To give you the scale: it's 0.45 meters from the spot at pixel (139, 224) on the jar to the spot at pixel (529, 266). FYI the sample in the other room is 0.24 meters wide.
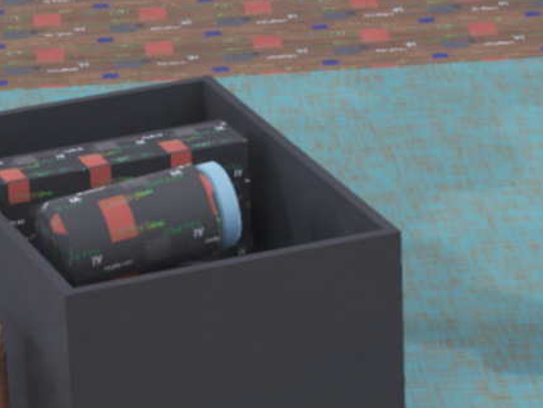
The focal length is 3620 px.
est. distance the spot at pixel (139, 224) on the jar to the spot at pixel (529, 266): 0.45 meters
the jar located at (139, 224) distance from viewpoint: 2.66 meters
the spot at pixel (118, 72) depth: 5.39 meters
